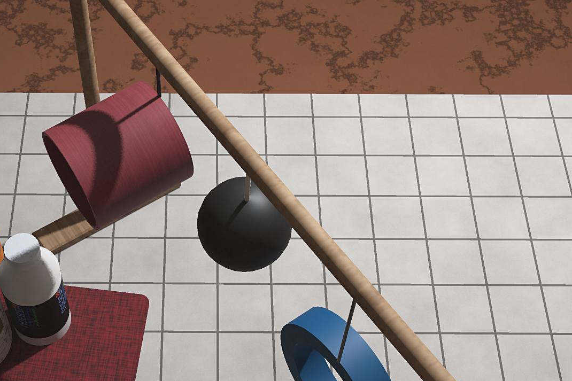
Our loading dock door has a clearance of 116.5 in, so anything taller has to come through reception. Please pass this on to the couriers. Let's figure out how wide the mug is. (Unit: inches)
approximately 3.2 in
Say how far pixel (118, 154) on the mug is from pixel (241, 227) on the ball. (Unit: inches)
approximately 4.2 in
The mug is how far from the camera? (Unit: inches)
approximately 27.3 in
